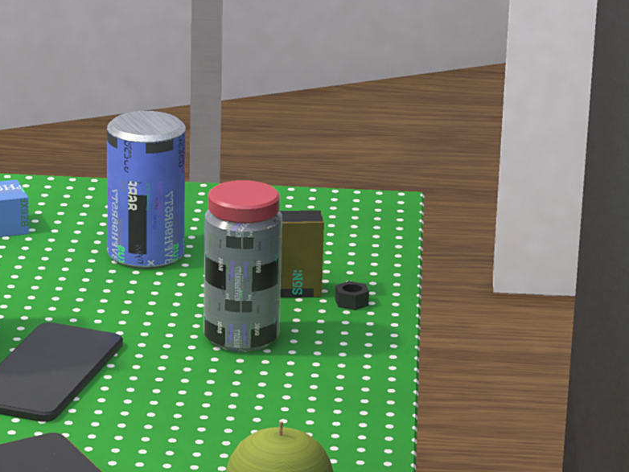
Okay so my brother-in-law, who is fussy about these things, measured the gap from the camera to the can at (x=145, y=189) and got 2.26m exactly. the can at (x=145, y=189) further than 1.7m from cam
yes

